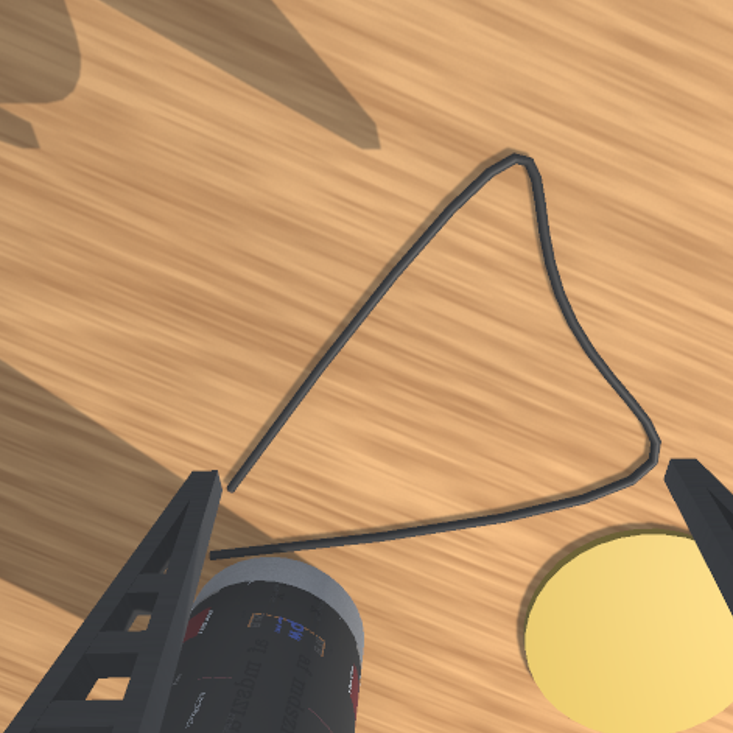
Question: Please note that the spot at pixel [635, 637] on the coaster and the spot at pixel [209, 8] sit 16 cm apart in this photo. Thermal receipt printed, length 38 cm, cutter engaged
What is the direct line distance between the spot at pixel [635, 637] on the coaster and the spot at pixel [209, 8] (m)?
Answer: 0.16

